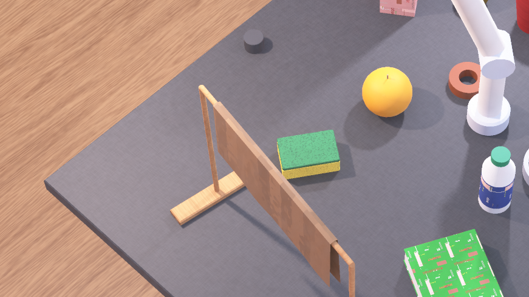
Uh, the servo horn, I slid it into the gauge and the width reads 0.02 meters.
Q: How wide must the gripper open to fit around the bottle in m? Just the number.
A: 0.05
